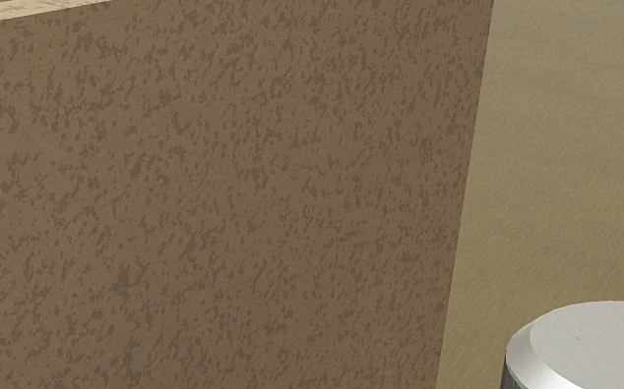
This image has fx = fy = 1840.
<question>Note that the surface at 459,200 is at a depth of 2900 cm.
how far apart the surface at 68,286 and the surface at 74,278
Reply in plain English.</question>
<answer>Close to 0.2 cm.</answer>
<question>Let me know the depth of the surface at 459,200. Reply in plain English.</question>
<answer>About 54.3 cm, going by the photo. Is 2900 cm a typo?</answer>
